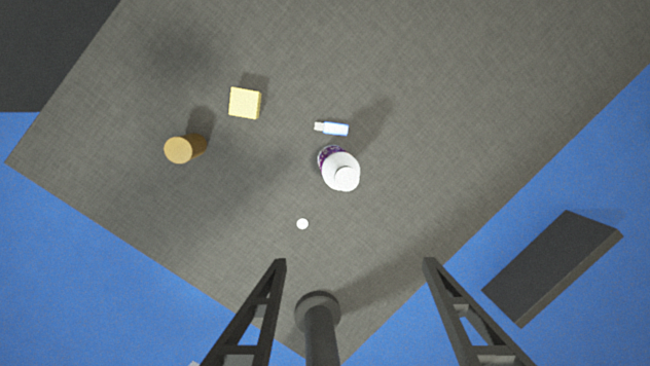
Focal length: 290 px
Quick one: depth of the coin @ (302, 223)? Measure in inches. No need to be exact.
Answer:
Around 21 inches
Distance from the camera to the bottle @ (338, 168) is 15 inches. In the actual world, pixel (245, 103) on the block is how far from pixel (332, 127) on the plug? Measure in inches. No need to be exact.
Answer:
Around 6 inches
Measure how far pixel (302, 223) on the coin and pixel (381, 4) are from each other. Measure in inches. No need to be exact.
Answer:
Around 15 inches
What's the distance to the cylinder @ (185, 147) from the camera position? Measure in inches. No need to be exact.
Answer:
Around 16 inches
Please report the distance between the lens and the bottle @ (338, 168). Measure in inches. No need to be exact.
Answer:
15 inches
